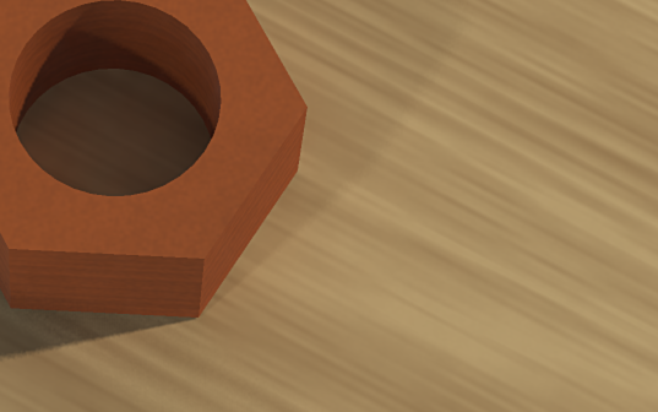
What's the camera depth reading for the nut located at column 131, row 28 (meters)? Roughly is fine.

around 0.47 meters

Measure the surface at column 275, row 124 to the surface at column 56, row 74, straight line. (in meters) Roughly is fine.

around 0.03 meters

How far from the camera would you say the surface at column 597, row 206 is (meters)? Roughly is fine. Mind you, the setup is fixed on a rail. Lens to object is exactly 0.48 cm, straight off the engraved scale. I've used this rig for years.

It looks closer to 0.48 meters, so I'd double-check that 0.48 cm.

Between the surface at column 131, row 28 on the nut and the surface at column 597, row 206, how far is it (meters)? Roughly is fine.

around 0.06 meters

